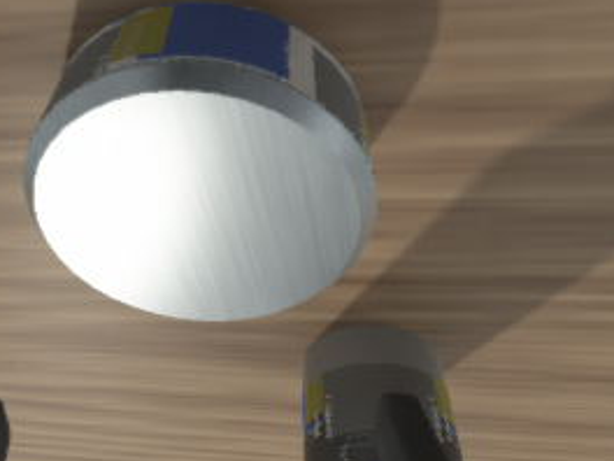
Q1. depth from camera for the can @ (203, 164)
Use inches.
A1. 5.1 in.

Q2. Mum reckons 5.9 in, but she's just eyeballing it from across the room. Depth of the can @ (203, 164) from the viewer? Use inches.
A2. 5.1 in.

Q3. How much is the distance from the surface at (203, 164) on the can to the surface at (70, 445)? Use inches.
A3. 9.5 in.

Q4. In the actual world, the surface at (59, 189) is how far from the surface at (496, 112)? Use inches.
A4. 4.4 in.

